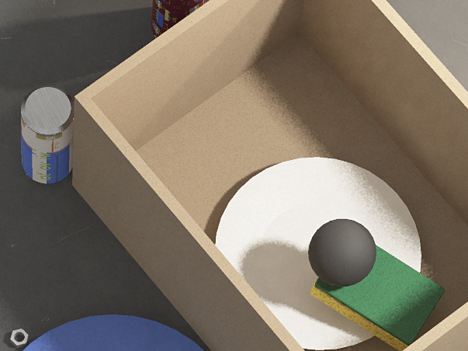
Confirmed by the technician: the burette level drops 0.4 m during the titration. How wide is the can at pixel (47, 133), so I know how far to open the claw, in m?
Around 0.05 m
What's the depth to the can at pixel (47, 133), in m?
Around 3.13 m
